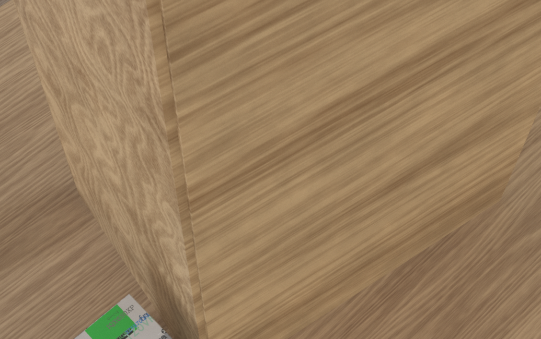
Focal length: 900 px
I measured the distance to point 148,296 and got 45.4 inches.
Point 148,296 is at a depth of 45.4 inches.
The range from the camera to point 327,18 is 25.9 inches.
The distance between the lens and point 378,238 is 42 inches.
